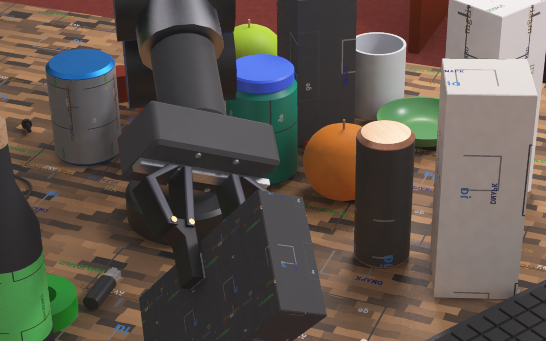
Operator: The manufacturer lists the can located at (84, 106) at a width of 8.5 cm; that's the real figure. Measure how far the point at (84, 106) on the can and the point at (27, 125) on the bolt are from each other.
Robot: Straight-line distance, the point at (84, 106) on the can to the point at (27, 125) on the bolt: 16.1 cm.
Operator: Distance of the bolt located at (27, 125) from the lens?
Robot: In camera coordinates, the bolt located at (27, 125) has a depth of 161.9 cm.
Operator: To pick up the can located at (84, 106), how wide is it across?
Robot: The physical width of the can located at (84, 106) comes out to 8.5 cm.
